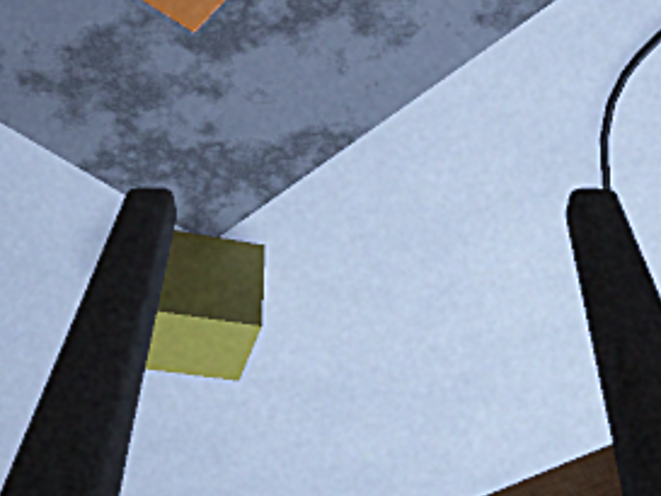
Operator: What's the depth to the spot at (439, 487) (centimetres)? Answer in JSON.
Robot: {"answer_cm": 65}
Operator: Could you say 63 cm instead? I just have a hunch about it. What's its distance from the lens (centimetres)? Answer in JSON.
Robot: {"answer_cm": 65}
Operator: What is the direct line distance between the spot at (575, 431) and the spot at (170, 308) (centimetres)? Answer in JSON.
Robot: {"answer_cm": 31.8}
